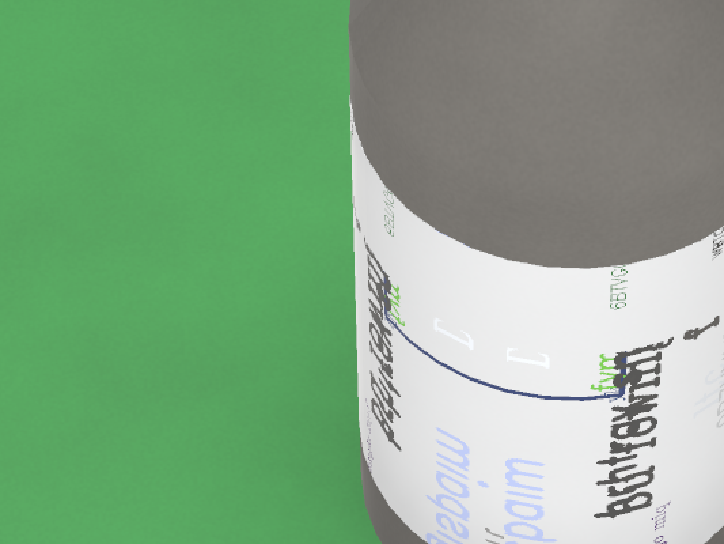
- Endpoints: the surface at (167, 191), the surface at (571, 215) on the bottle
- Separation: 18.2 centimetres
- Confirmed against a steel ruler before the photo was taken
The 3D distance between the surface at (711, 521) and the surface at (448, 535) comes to 4.8 centimetres.
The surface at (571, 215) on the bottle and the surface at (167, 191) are 18.2 centimetres apart.
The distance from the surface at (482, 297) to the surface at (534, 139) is 4 centimetres.
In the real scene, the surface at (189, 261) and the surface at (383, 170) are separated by 14.2 centimetres, point to point.
